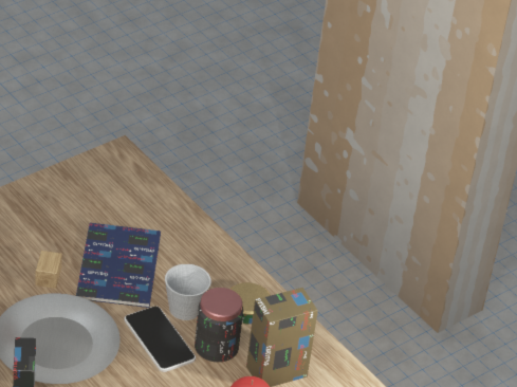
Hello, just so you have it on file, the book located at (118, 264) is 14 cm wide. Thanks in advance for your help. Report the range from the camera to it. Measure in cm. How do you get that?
Physical size ≈ 14.0 cm (your figure)
Edges: (82, 259), (154, 270)
Size in the image = √((154 − 82)² + (270 − 259)²) = 73 px
Focal length ≈ 2140 px
Distance from the camera = focal length × physical size ÷ size in the image = 2140 × 14.0 ÷ 73 = 410.4 cm
